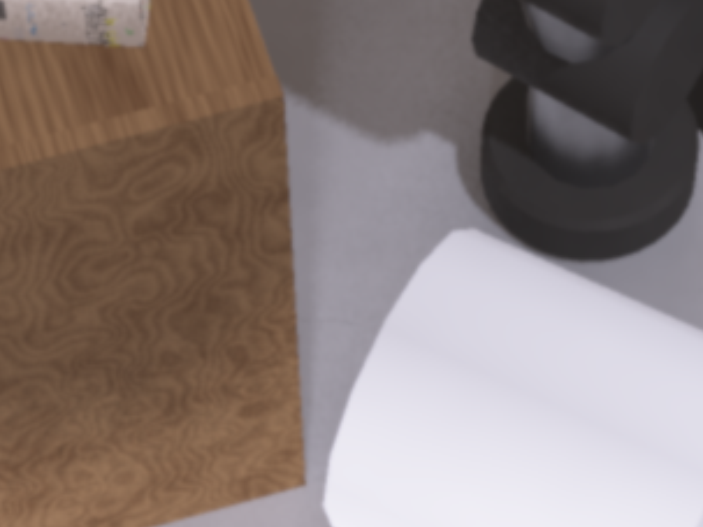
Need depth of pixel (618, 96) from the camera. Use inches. Pixel (618, 96) is at a depth of 67.6 inches.
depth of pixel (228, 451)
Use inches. Measured from the camera, pixel (228, 451) is 67.8 inches away.
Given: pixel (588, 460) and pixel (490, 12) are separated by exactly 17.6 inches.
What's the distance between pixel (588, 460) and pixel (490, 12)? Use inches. Measured in 3D, the distance from pixel (588, 460) to pixel (490, 12) is 17.6 inches.
